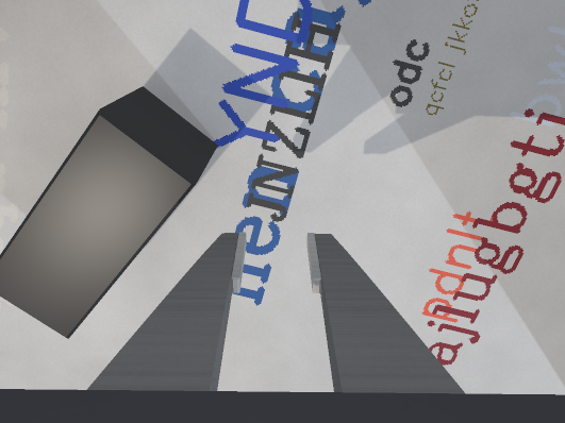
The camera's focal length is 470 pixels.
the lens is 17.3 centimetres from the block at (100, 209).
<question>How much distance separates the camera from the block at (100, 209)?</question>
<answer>17.3 centimetres</answer>
